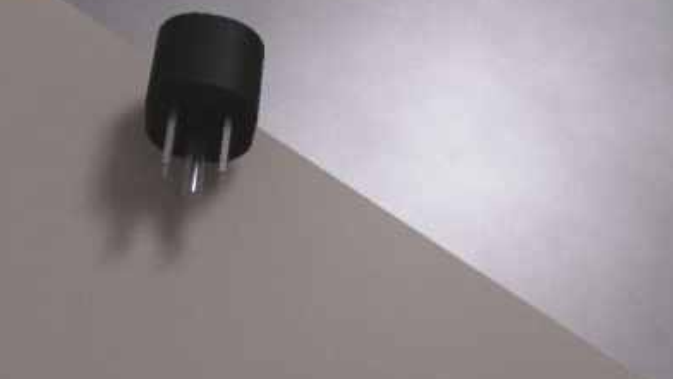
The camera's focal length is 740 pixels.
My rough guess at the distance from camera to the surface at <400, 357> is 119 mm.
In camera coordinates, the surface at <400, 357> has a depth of 186 mm.
